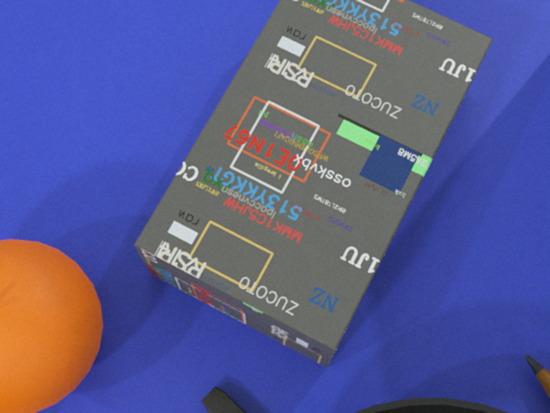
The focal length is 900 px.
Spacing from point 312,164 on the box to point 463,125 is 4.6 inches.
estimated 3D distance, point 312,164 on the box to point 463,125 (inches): 4.6
